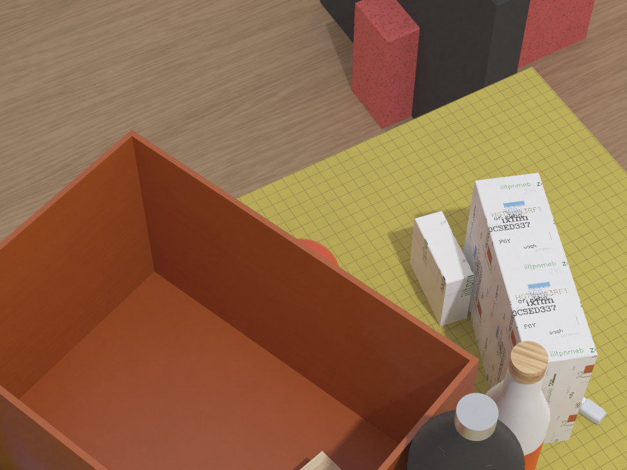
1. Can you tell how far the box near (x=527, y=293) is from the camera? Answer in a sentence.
The distance from the camera to the box near (x=527, y=293) is 119 centimeters.
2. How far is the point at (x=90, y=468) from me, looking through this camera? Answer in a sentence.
The camera is separated from the point at (x=90, y=468) by 103.6 centimeters.
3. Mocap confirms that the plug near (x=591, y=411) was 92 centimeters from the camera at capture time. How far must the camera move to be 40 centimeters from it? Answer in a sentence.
It works out to 52 centimeters.
